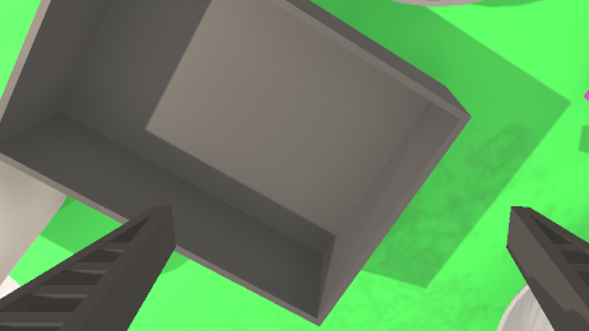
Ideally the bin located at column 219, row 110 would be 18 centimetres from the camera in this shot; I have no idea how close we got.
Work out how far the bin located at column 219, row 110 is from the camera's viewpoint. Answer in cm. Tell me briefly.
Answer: Estimated at 32.3 centimetres.
